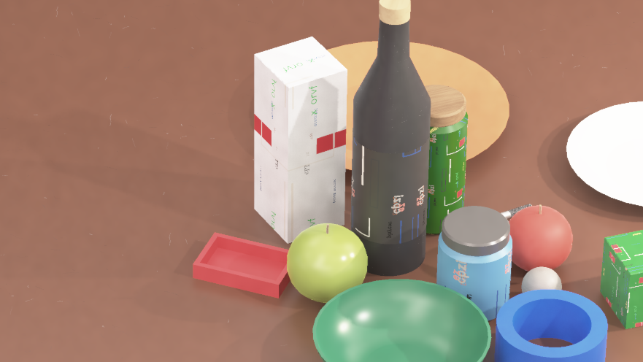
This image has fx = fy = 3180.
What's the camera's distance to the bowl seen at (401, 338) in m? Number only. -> 3.1
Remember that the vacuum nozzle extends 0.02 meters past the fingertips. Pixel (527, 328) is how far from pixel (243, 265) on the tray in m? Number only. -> 0.3
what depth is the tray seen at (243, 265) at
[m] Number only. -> 3.19
